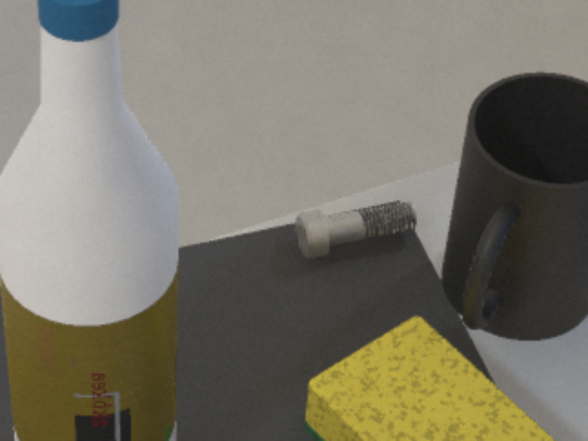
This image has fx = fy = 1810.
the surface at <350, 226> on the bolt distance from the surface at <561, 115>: 12.4 cm
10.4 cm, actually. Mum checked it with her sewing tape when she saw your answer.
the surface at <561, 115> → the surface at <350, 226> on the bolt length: 10.4 cm
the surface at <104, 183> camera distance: 58.7 cm
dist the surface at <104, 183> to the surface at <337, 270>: 24.1 cm
